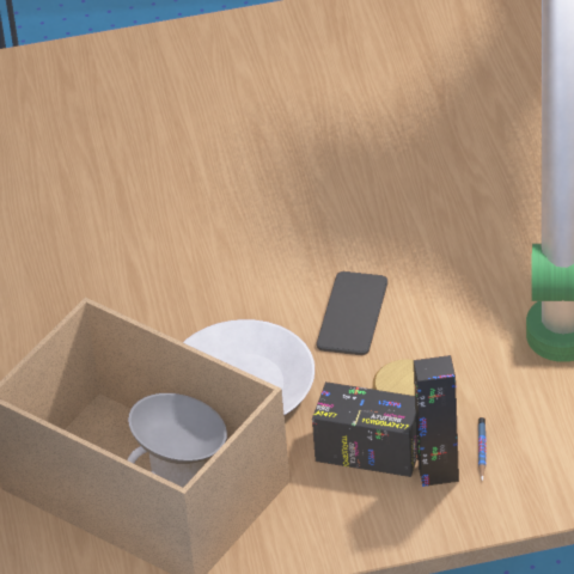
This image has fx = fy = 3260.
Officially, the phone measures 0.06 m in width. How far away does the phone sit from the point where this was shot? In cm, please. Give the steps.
True size ≈ 6.0 cm (from the question)
Opposite edges: (326, 306), (377, 320)
Size in pixels = √((377 − 326)² + (320 − 306)²) = 53 px
Distance from the camera = focal length × true size ÷ size in pixels = 3260 × 6.0 ÷ 53 = 369.1 cm
